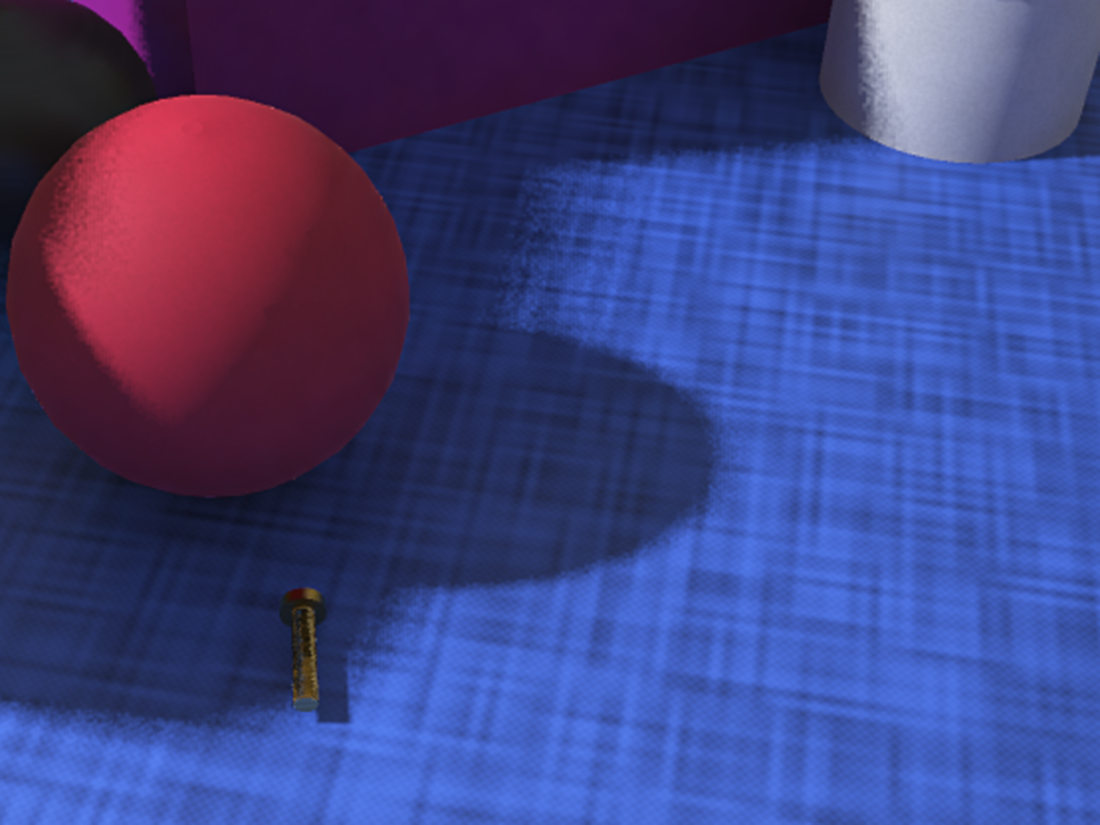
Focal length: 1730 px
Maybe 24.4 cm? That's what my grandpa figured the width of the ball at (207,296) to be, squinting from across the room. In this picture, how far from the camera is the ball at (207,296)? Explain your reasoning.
Actual span ~ 6.4 cm
Edge pixels: (6, 296), (407, 296)
Apparent span = 407 - 6 = 401 px
Depth = focal length * actual span / apparent span = 1730 * 6.4 / 401 = 27.6 cm
